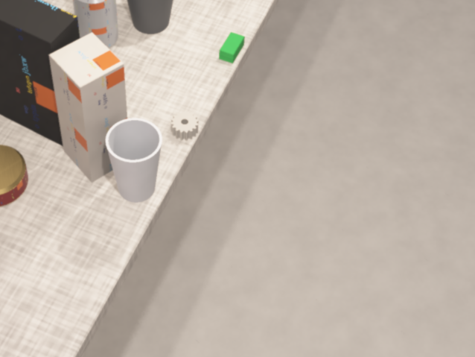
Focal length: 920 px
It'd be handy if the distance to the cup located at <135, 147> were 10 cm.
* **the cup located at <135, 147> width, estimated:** 6.1 cm.
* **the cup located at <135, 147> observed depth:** 122.3 cm.
